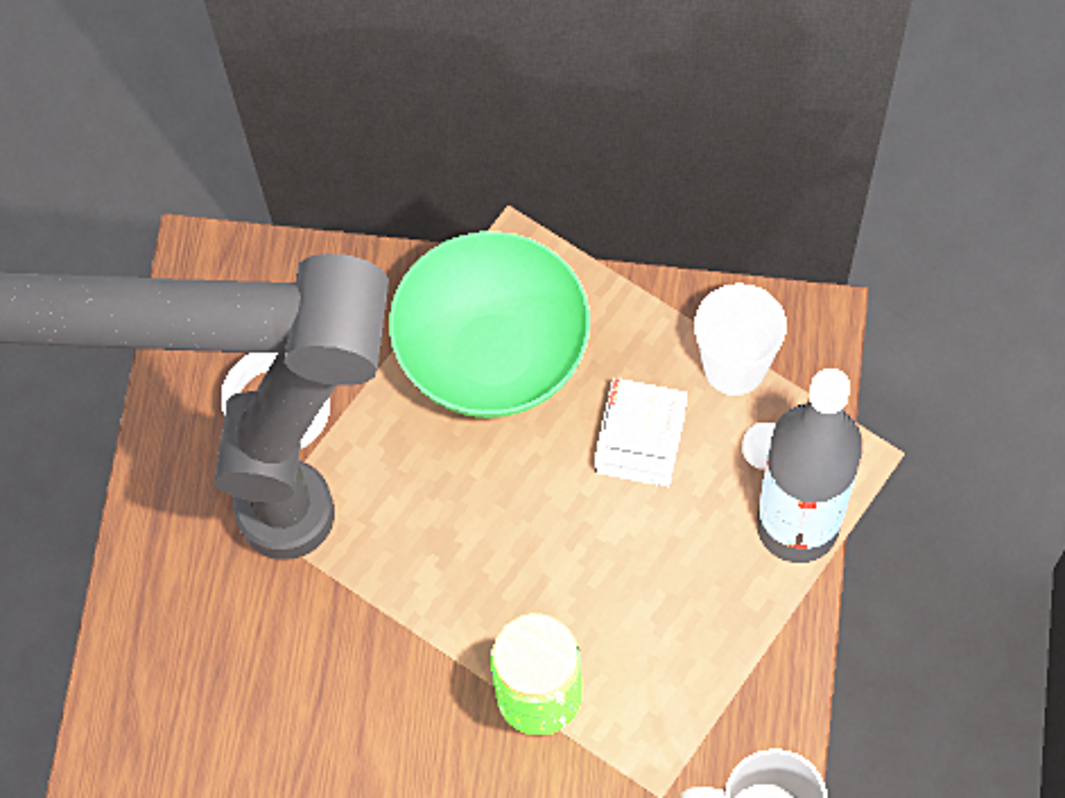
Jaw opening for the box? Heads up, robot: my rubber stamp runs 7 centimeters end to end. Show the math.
Depth ~ 194.8 cm
Endpoints: (604, 424), (677, 440)
Size in pixels = sqrt((677 - 604)**2 + (440 - 424)**2) = 75 px
Focal length ~ 2160 px
Actual size = depth * size in pixels / focal length = 194.8 * 75 / 2160 = 6.8 cm
